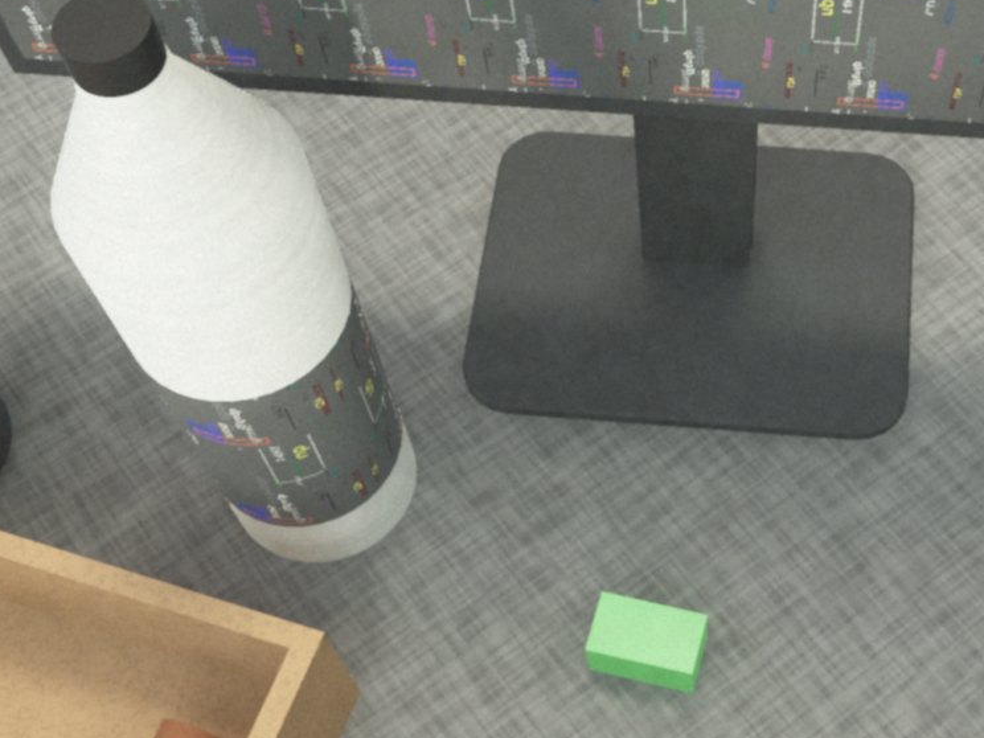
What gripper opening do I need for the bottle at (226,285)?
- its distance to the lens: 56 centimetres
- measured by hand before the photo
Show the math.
Depth = 56.0 cm, as given
Opposite edges: (122, 335), (323, 207)
Apparent size = sqrt((323 - 122)**2 + (335 - 207)**2) = 238 px
Focal length ~ 1560 px
Physical size = depth * apparent size / focal length = 56.0 * 238 / 1560 = 8.5 cm
